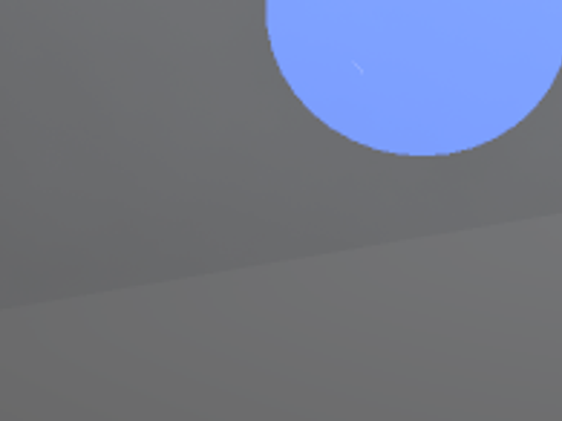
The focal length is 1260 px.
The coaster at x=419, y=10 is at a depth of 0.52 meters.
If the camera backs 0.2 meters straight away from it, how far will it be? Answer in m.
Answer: 0.72
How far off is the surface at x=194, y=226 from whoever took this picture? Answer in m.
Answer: 0.6
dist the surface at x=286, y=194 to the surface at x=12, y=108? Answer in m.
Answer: 0.128
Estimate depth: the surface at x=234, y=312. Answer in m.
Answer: 0.627
